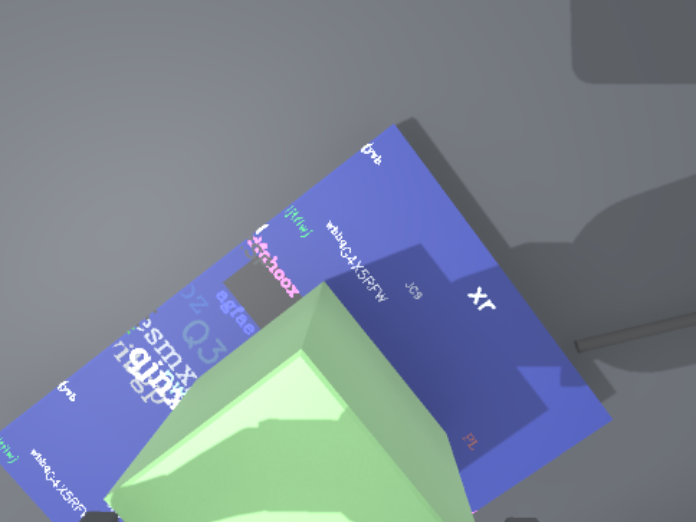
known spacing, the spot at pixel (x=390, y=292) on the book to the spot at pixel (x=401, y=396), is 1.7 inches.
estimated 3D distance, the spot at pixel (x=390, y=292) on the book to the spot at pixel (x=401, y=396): 1.7 inches
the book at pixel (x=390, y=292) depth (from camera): 9.5 inches
